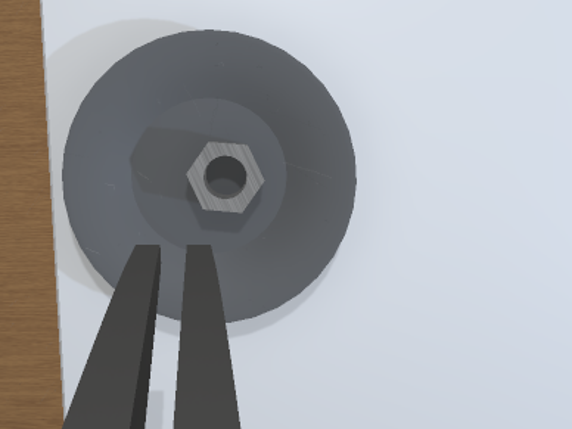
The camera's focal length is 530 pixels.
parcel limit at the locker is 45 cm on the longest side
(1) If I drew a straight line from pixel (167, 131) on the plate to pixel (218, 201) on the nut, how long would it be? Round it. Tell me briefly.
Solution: Just about 5 cm.
